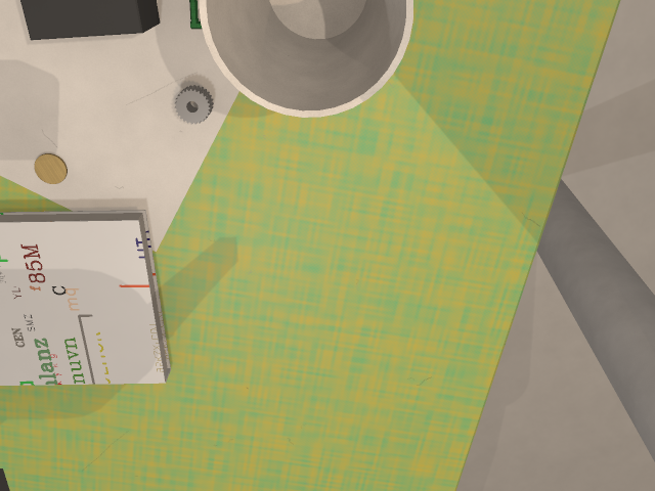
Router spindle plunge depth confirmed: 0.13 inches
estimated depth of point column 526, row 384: 57.7 inches.
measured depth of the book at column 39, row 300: 18.1 inches.
